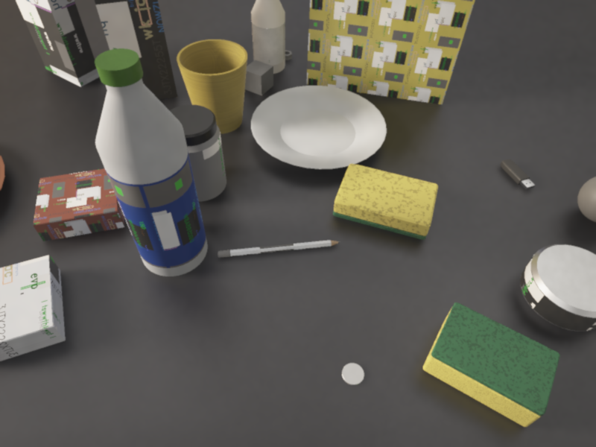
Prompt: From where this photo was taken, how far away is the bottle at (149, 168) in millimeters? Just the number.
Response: 351

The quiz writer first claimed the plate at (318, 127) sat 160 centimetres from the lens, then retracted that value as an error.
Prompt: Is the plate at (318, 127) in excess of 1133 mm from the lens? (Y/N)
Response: N

